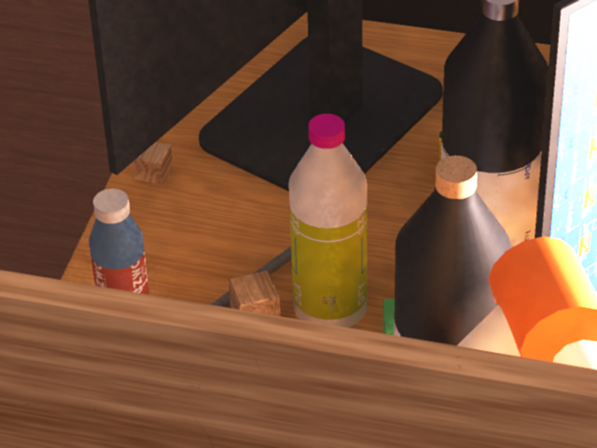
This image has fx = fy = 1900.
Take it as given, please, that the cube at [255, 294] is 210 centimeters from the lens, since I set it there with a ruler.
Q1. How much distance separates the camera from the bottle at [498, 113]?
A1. 196 centimeters.

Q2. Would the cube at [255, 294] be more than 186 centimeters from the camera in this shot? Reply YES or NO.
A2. YES.

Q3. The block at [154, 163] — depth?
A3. 228 centimeters.

